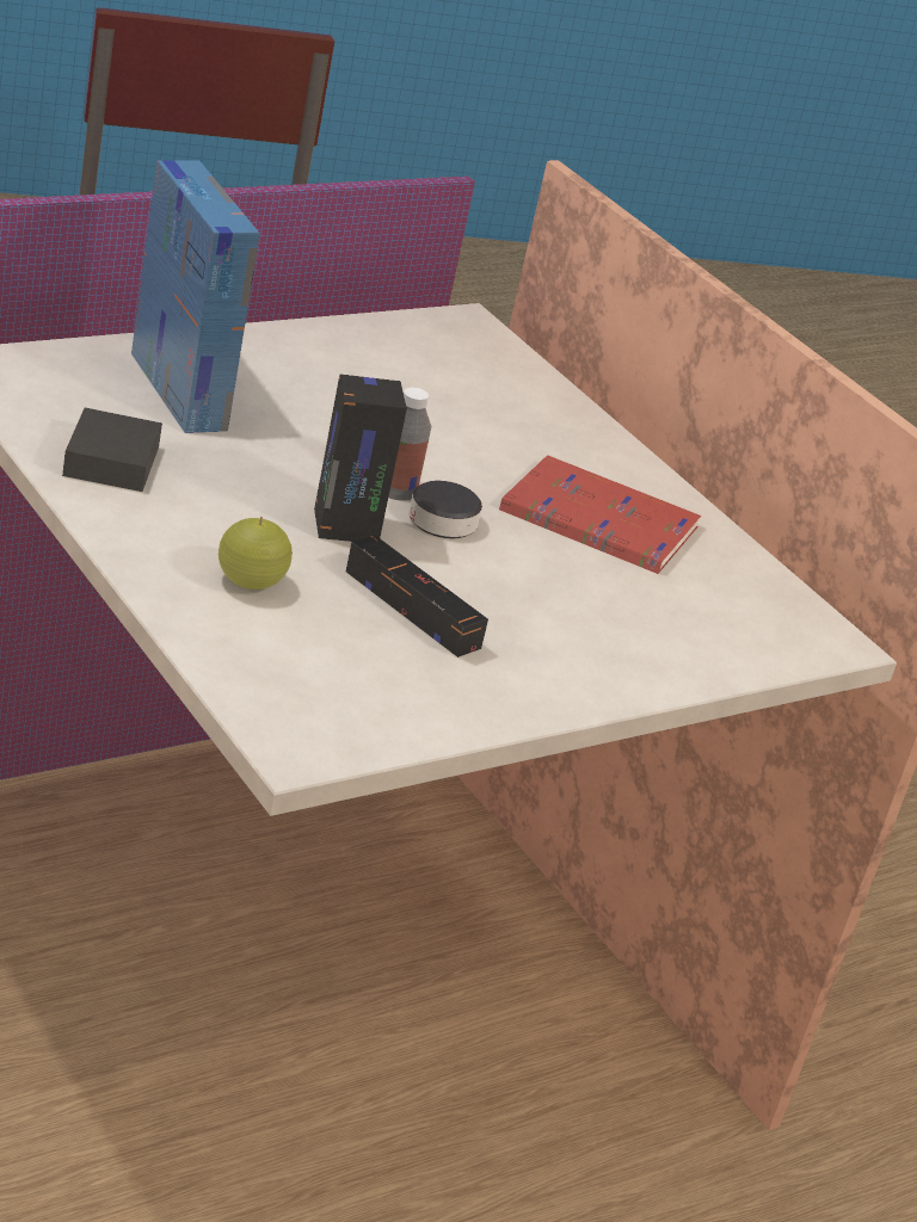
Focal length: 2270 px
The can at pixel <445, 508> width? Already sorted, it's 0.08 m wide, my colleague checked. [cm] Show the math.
Actual span ≈ 8.0 cm, as given
No estimate is needed, so the answer is 8.0 cm.
